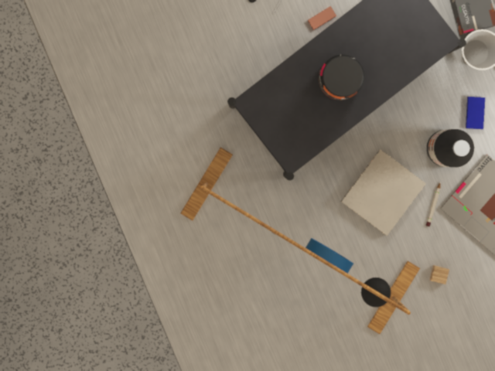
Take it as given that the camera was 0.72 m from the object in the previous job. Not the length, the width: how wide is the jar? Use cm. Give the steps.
Distance ~ 343.2 cm
Opposite edges: (319, 77), (363, 77)
Apparent span = 363 - 319 = 44 px
Focal length ~ 1840 px
Physical span = distance * apparent span / focal length = 343.2 * 44 / 1840 = 8.2 cm
